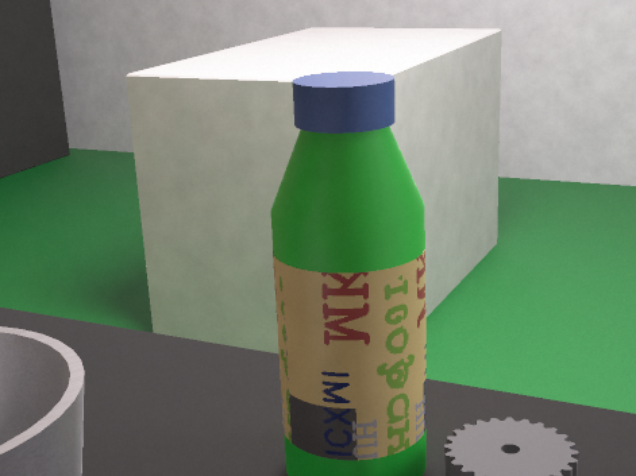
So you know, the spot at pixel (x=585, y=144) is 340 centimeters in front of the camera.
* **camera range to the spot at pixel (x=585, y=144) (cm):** 340
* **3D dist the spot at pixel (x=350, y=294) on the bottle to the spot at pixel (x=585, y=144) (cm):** 322.7
